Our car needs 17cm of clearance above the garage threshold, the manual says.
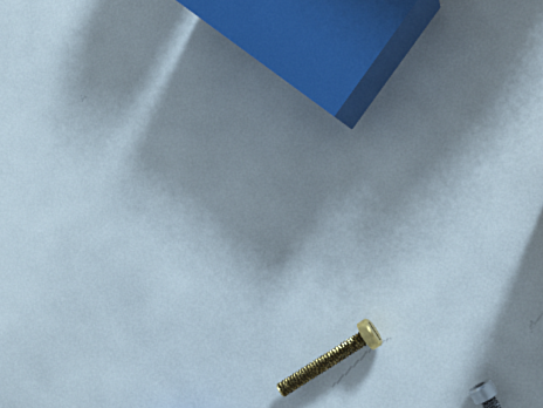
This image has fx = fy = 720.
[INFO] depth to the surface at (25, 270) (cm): 31
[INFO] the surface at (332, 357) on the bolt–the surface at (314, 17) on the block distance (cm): 12
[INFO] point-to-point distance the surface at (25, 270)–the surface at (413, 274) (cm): 16
